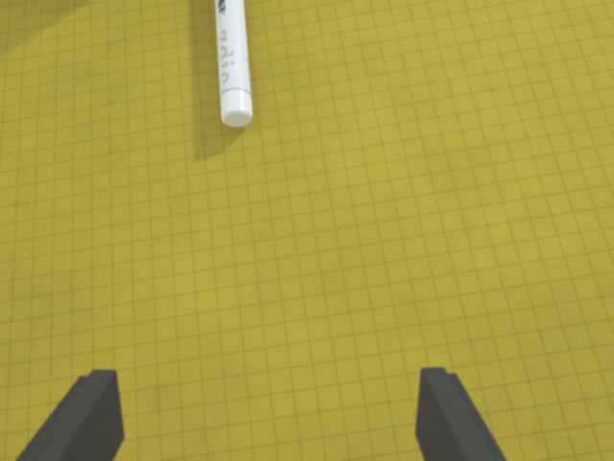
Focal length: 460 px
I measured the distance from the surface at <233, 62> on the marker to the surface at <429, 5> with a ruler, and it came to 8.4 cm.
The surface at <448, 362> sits 14.9 cm from the camera.
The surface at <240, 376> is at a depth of 15.3 cm.
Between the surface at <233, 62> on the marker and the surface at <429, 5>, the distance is 8.4 cm.
